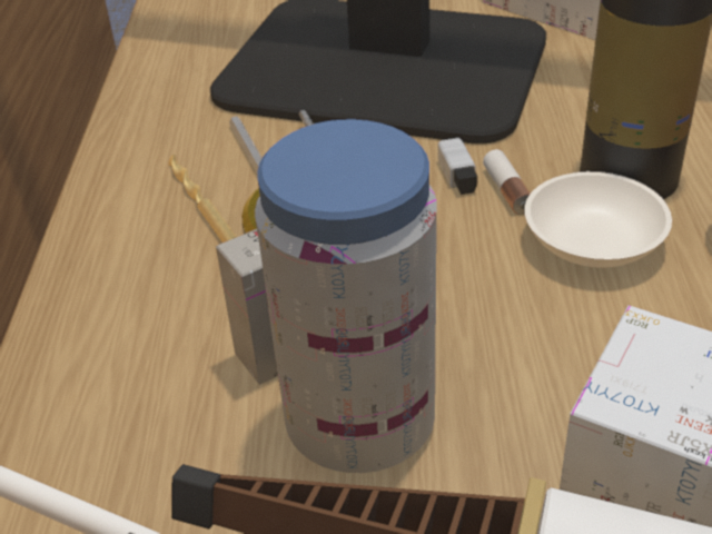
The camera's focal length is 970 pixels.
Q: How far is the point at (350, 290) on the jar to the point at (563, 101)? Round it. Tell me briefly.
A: Around 0.36 meters, point to point.
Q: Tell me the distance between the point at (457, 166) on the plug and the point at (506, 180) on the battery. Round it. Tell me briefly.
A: Somewhere around 0.03 meters.
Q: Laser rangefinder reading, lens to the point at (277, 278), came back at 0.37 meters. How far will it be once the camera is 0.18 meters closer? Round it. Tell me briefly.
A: That comes to 0.19 meters.
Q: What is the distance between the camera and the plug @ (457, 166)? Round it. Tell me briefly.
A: 0.59 meters from the camera.
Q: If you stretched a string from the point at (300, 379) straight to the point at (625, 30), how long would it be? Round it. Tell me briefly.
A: 0.26 meters
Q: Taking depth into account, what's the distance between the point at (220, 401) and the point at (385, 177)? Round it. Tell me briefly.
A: It comes to 0.17 meters.
